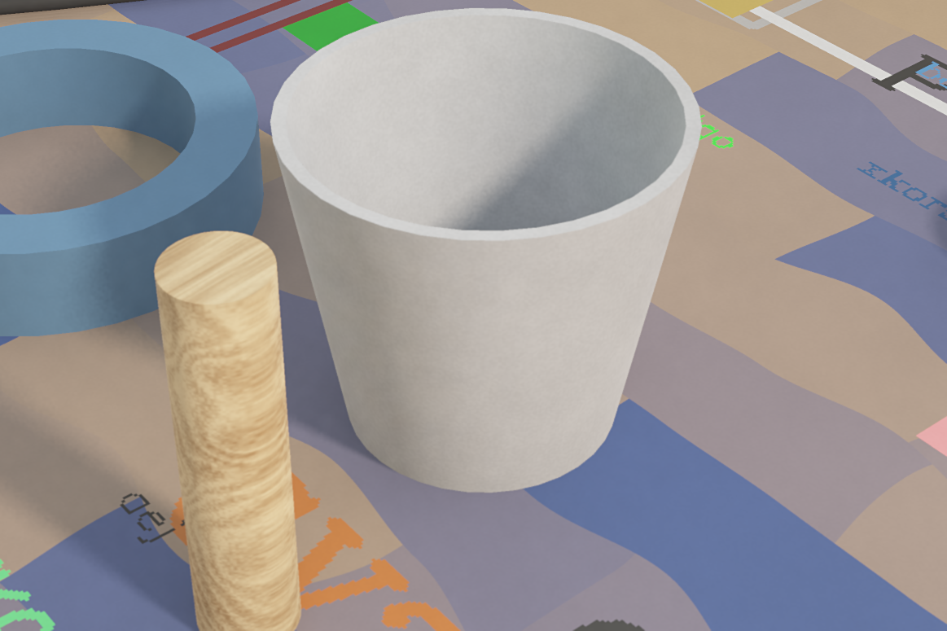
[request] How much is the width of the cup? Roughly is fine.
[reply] Approximately 8 cm.
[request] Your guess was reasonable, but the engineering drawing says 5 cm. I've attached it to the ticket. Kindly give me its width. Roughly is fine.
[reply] 5 cm.
